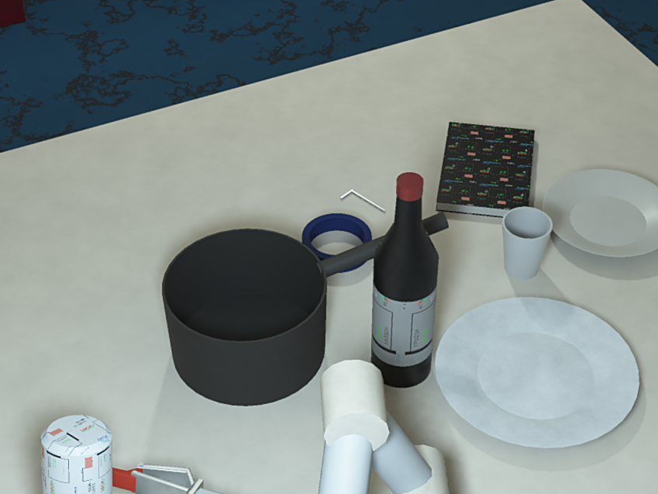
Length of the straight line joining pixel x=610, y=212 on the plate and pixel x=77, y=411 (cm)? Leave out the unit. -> 79
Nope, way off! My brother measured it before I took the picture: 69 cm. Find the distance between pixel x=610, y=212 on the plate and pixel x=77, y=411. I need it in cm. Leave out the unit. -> 69
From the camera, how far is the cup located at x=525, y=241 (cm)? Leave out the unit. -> 149
